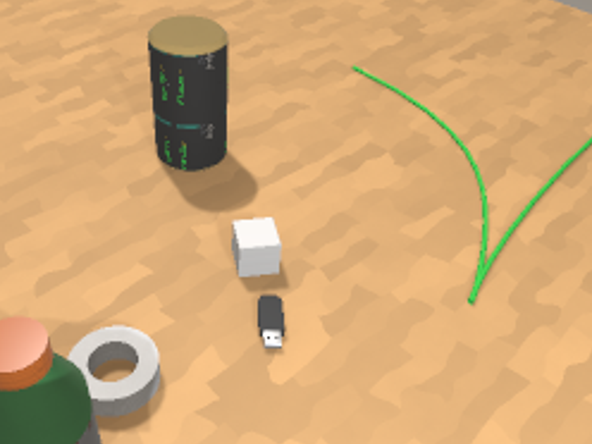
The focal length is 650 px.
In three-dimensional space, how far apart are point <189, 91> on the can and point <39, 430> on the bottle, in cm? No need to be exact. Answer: 33
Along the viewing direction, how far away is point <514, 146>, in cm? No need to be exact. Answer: 67
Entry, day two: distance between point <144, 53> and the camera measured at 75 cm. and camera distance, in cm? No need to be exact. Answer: 75
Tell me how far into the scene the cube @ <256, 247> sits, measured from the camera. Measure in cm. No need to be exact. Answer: 48
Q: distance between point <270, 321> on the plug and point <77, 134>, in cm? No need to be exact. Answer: 30
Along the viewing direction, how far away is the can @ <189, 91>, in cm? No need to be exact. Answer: 53
